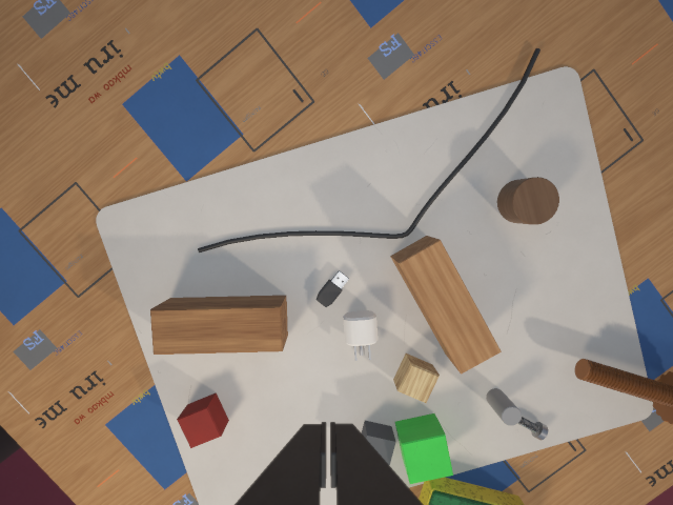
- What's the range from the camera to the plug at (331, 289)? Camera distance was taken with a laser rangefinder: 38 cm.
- From what you told me, 38 cm.
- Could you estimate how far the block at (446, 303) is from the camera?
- That's 34.1 cm.
